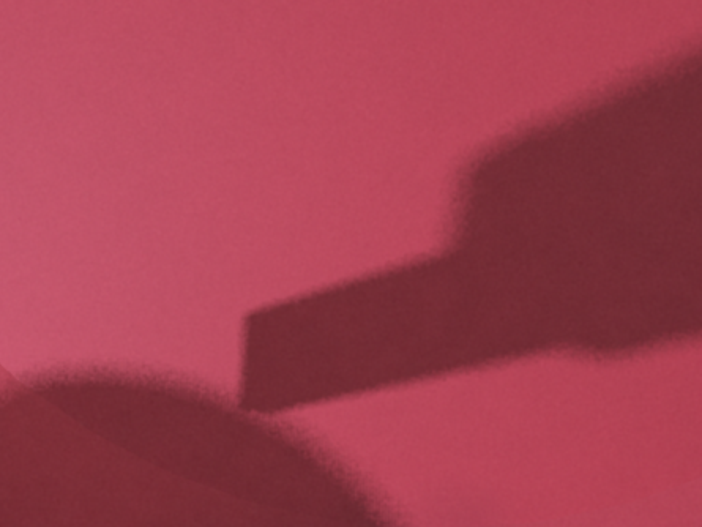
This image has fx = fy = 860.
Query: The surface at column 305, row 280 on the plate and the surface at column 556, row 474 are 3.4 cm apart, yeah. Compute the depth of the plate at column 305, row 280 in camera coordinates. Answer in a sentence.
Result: The distance from the camera to the plate at column 305, row 280 is 8.8 cm.
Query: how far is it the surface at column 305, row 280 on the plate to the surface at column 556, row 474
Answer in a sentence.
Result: A straight line from the surface at column 305, row 280 on the plate to the surface at column 556, row 474 would be 3.4 cm long.
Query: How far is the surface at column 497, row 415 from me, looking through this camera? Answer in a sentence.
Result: Along the camera's viewing axis, the surface at column 497, row 415 is 9 cm out.
